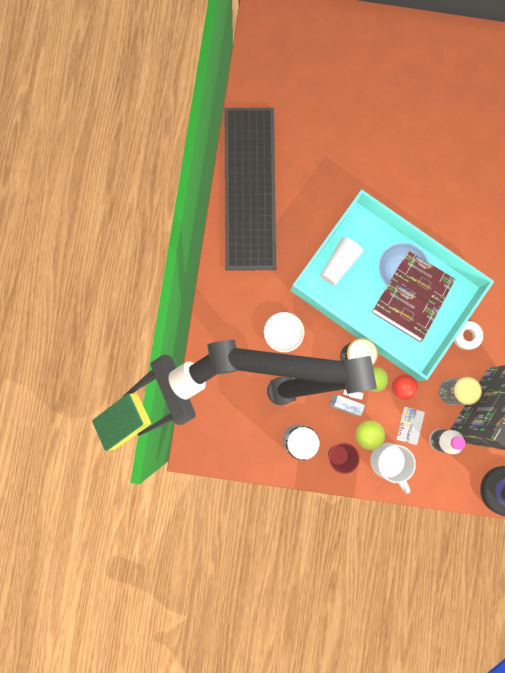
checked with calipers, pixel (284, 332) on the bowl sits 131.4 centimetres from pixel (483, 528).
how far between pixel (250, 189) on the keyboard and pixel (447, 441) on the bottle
Straight line: 79.5 centimetres.
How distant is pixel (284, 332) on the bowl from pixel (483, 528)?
I get 131.4 centimetres.
